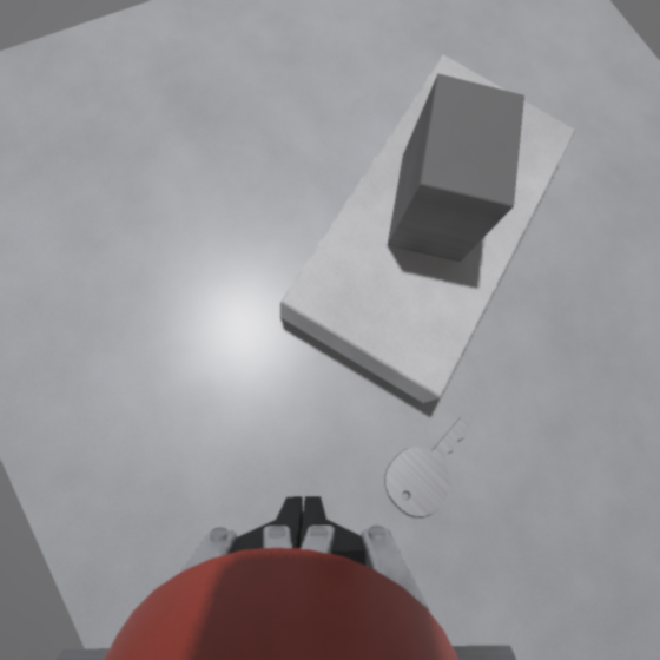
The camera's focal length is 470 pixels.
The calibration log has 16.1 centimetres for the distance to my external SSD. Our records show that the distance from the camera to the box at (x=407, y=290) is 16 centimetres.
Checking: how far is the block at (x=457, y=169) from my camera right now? 12.8 centimetres
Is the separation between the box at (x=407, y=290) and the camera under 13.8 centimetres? no
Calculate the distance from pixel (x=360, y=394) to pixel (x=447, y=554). 6.1 centimetres
